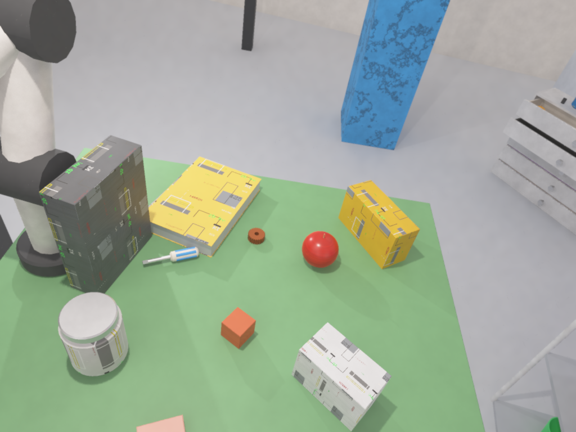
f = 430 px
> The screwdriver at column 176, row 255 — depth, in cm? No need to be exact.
~81 cm
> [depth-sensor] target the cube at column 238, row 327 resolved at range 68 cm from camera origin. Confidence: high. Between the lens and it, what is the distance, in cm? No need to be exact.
68 cm
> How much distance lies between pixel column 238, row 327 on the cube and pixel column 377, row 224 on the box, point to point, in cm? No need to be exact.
~34 cm
